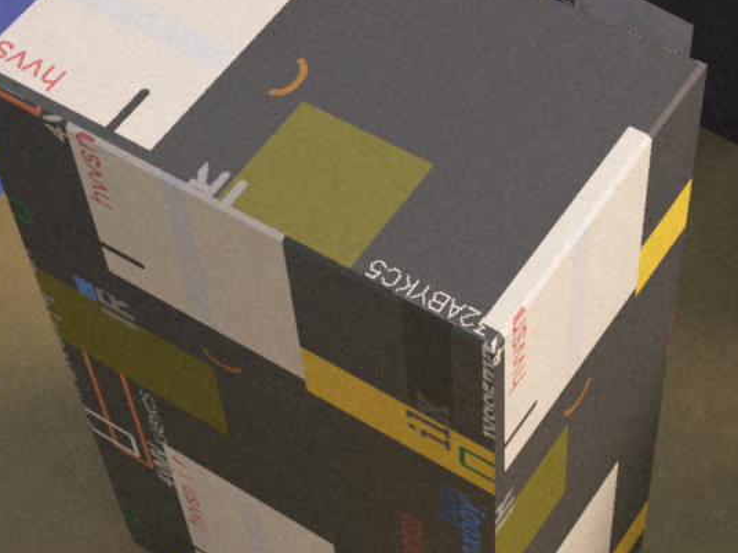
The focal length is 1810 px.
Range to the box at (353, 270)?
0.245 metres.
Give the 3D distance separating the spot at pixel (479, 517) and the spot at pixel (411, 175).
0.058 metres.
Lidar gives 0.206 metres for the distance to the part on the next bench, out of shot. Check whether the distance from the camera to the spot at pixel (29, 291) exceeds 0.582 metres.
No.
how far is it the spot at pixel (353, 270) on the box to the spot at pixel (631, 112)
0.047 metres.
